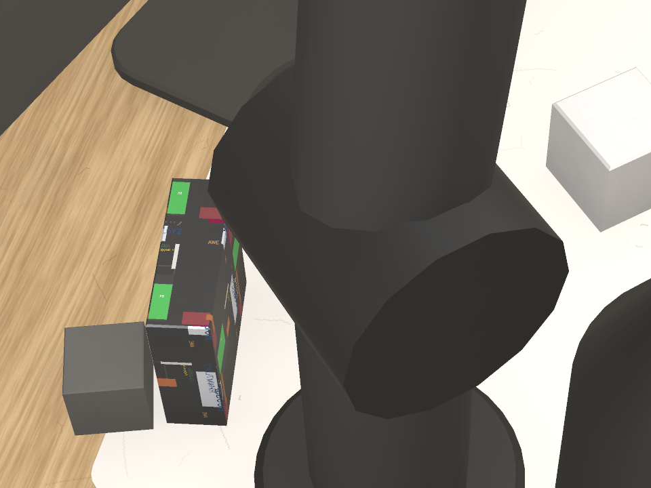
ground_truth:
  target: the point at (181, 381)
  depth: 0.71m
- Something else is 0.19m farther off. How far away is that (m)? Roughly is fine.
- 0.9m
